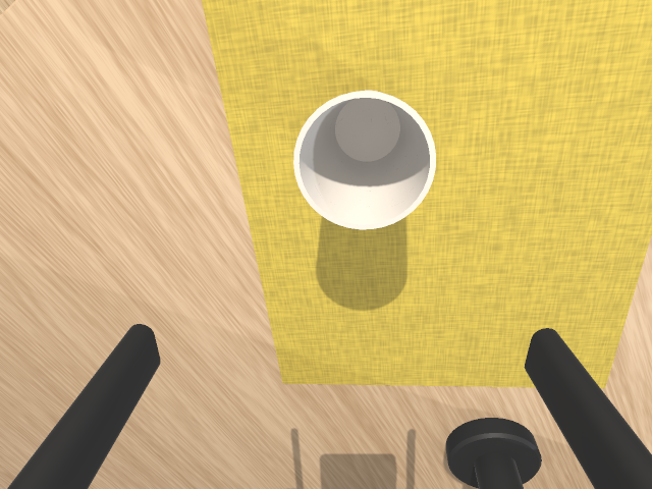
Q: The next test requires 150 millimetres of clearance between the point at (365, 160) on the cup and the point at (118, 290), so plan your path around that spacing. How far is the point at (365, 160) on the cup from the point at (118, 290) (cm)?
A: Looks like 26.3 centimetres.
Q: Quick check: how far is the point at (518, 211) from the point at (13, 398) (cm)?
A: Roughly 58.1 centimetres in a straight line.
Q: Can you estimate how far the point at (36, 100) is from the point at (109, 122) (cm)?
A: 5.6 centimetres or so.
